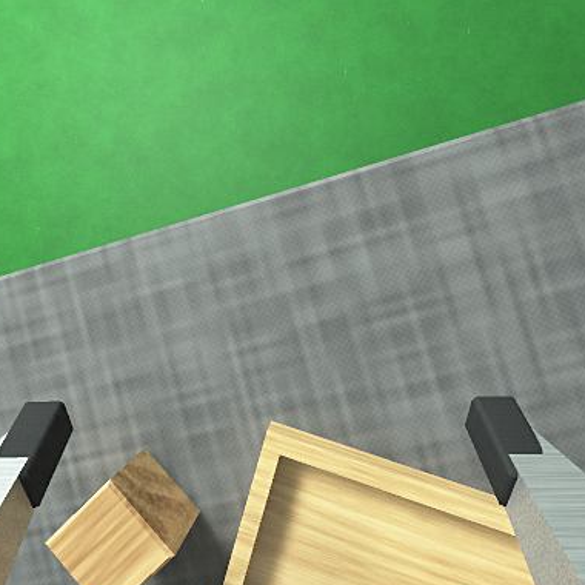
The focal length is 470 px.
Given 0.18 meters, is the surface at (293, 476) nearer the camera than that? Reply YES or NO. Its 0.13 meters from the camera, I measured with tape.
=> YES.
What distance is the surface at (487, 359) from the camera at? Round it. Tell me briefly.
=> It's 0.13 meters away.
